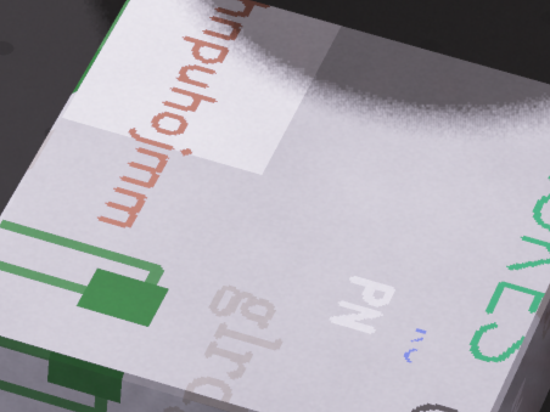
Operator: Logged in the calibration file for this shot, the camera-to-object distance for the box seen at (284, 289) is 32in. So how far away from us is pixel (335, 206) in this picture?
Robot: About 32.6in.
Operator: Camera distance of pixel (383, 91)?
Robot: About 33.4in.
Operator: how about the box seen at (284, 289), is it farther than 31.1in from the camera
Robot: Yes.
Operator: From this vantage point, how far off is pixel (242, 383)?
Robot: About 31.4in.
